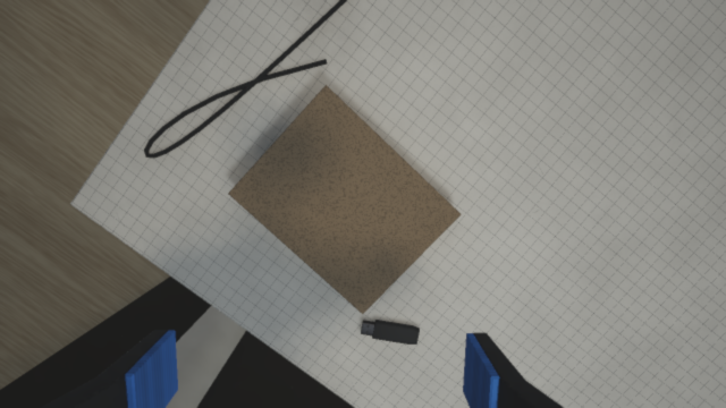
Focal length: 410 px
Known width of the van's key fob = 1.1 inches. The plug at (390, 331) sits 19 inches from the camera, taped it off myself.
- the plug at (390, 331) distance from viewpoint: 19 inches
